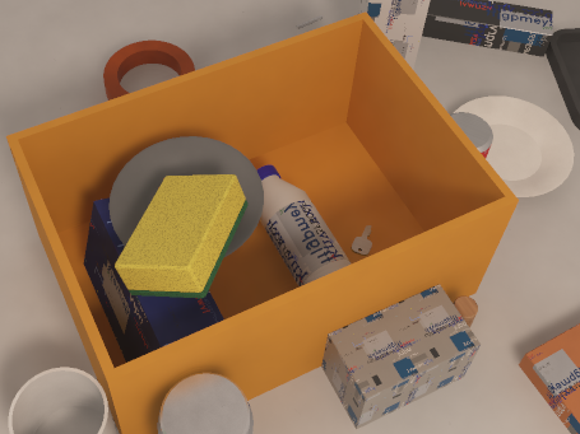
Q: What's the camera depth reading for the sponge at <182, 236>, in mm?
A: 722 millimeters
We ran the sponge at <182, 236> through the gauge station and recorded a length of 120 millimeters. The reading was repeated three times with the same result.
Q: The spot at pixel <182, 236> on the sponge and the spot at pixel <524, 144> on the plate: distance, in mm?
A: 484 millimeters
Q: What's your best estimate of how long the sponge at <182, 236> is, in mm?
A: 120 millimeters
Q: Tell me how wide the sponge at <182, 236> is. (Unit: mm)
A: 81 millimeters
